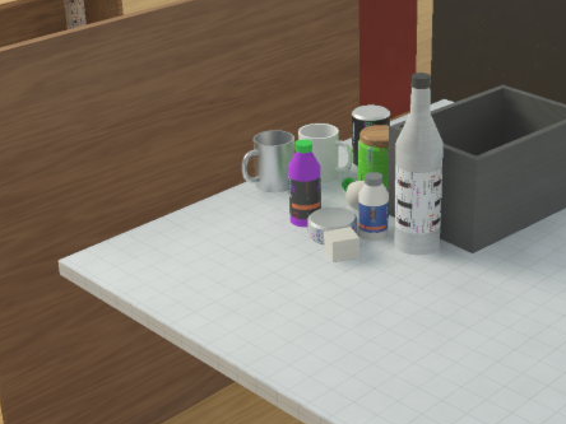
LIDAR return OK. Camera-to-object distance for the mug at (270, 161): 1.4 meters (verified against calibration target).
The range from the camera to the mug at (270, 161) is 1.4 meters.
